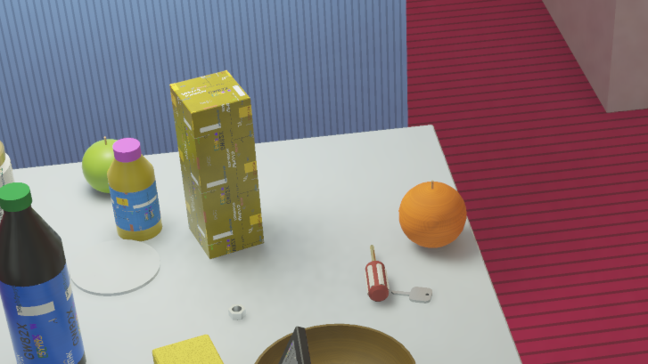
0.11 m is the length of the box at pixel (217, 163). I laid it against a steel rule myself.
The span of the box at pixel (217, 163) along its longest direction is 0.11 m.
